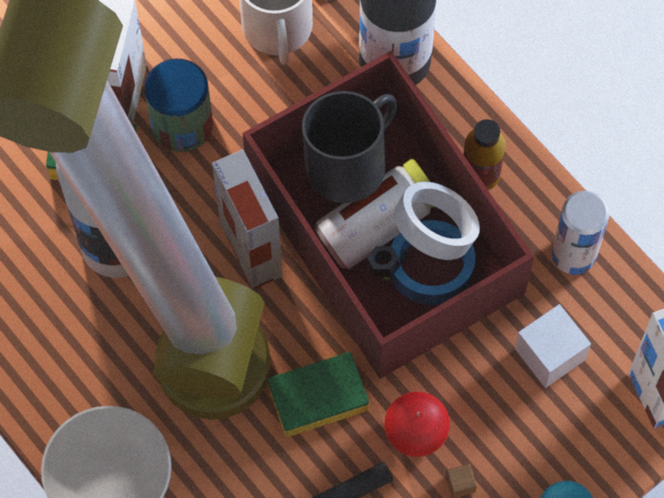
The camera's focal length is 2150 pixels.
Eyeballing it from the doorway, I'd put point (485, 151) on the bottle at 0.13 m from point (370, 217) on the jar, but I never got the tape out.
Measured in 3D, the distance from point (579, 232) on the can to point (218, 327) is 0.42 m.
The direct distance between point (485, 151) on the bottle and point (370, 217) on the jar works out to 0.15 m.
